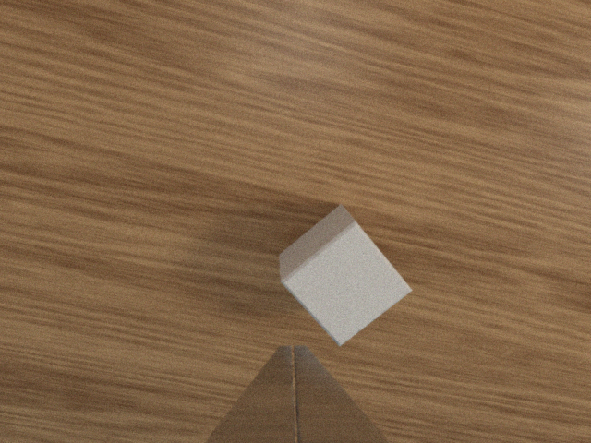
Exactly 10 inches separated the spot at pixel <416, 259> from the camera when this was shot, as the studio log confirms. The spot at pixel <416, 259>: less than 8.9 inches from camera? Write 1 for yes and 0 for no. 0
